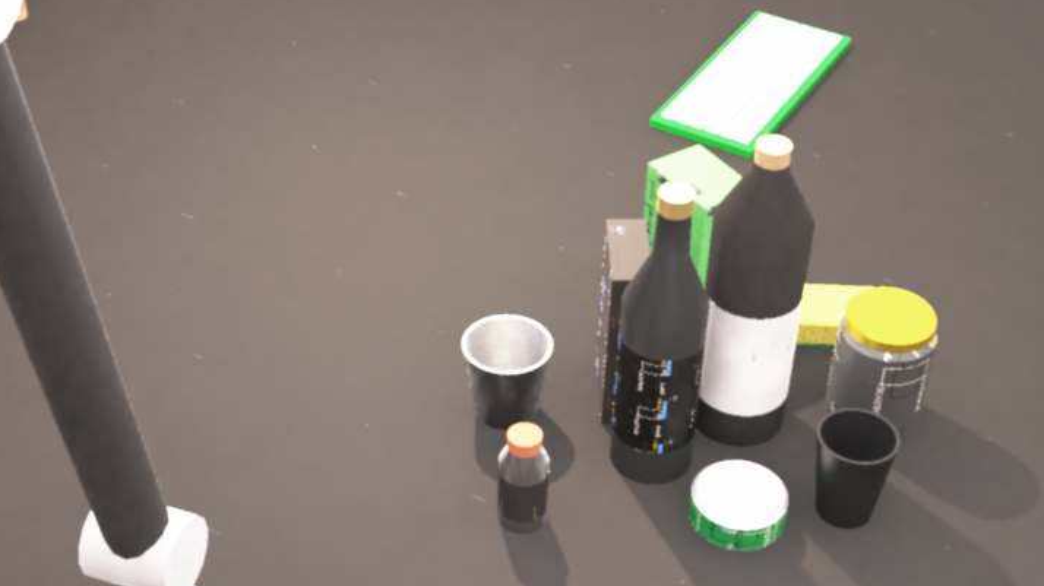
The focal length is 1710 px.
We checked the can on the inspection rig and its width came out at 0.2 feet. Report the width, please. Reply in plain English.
0.2 feet
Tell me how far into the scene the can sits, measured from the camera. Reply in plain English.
The depth is 3.6 feet.
